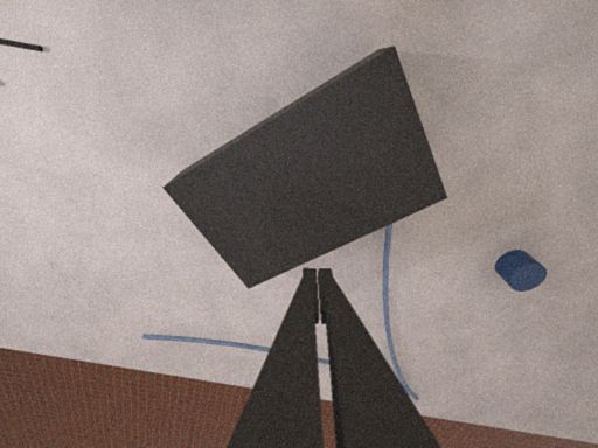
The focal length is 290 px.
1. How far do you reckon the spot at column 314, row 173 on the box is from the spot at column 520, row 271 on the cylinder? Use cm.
Approx. 24.9 cm.
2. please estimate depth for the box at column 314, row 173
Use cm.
Approx. 22.9 cm.
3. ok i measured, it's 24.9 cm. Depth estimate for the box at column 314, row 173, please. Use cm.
24.9 cm.
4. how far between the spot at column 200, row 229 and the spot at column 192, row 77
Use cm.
Approx. 13.9 cm.
